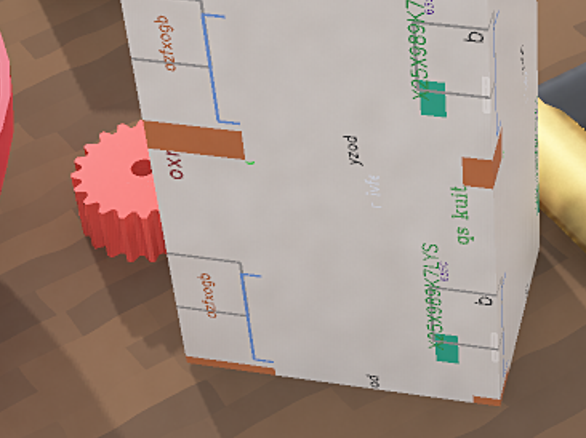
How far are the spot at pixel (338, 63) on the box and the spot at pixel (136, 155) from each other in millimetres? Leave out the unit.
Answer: 150
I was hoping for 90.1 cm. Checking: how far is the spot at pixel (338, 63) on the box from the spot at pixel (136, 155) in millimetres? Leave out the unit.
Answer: 150
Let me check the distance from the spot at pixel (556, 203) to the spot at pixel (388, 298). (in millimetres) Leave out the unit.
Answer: 78
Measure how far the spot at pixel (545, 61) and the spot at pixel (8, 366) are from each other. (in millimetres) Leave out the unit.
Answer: 206
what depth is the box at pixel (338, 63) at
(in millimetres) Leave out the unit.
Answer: 525
